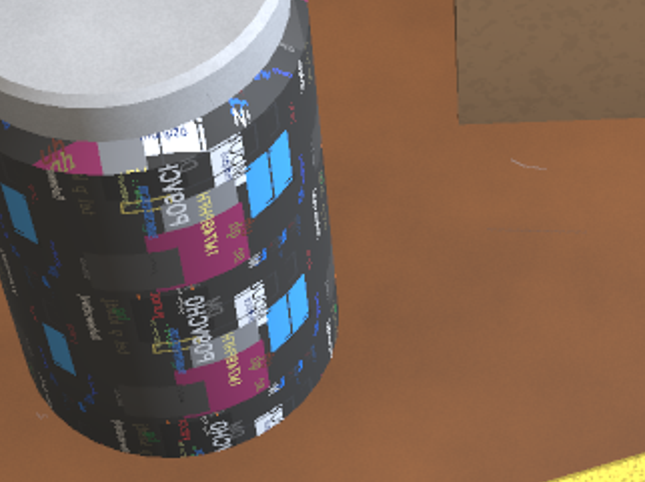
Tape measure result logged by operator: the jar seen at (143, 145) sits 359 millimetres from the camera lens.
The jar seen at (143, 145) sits 359 millimetres from the camera.
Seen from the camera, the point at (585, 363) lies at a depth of 448 millimetres.
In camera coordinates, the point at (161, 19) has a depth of 359 millimetres.
